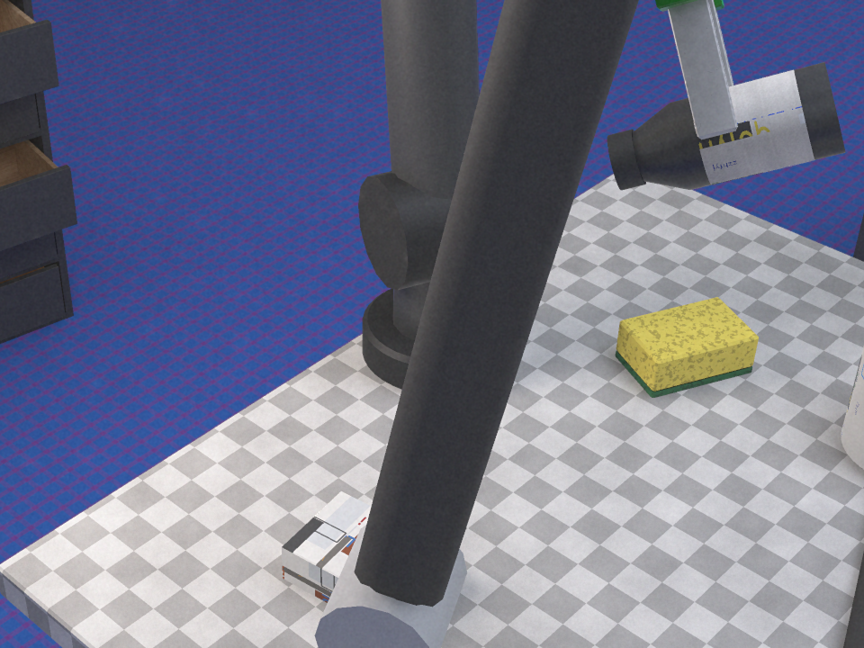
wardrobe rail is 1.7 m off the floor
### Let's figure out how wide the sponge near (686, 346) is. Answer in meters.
It's about 0.067 m across.

